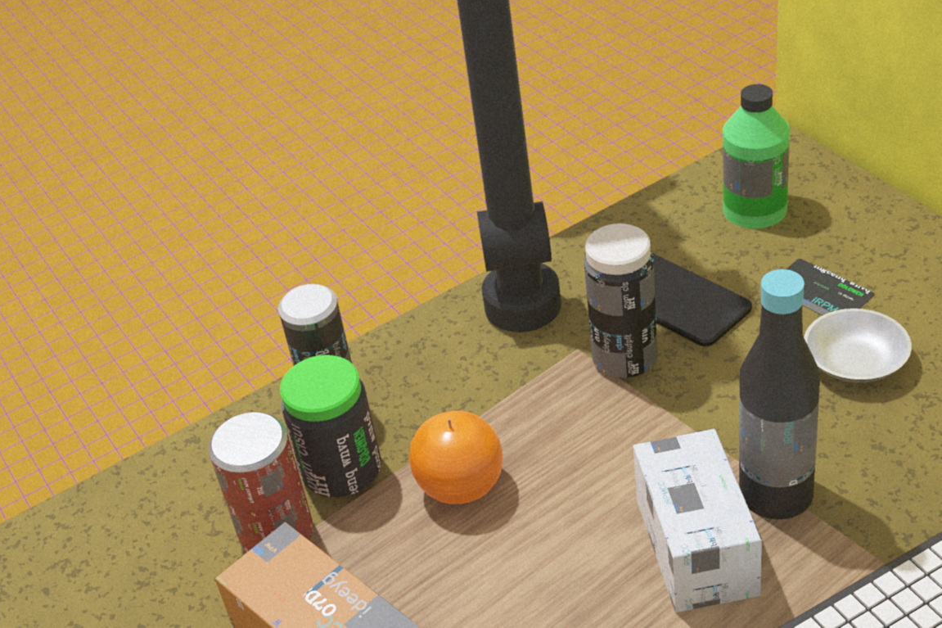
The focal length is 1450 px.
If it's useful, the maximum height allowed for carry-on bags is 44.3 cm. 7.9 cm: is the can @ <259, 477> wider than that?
nope
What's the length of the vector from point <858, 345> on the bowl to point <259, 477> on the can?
56.1 cm
